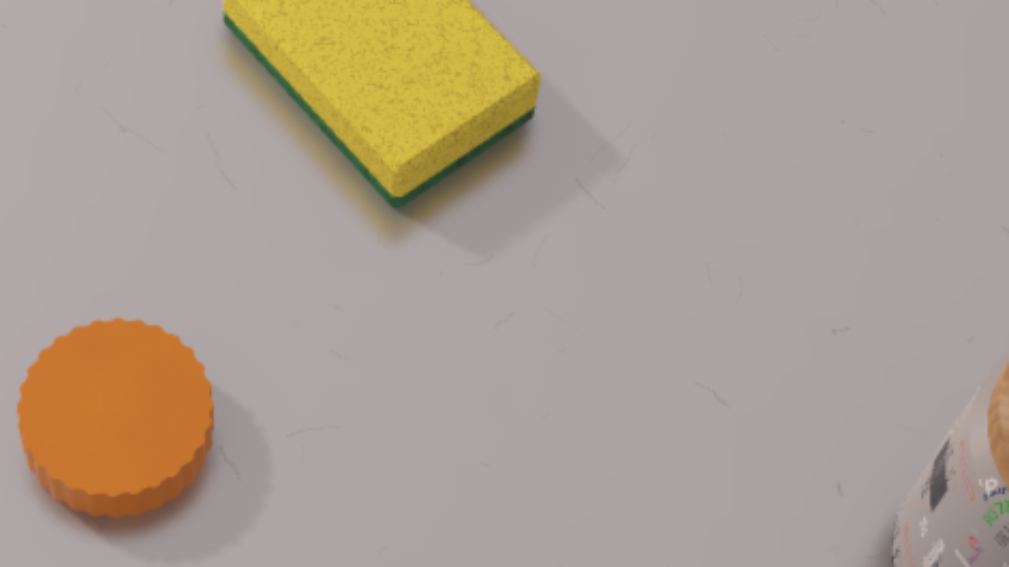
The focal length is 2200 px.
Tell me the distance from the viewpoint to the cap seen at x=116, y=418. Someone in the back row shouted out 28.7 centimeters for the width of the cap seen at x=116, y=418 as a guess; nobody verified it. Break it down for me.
True size ≈ 5.6 cm
Endpoints: (20, 418), (212, 418)
Apparent size = 212 - 20 = 192 px
Distance from the camera = focal length · true size / apparent size = 2200 · 5.6 / 192 = 64.2 cm
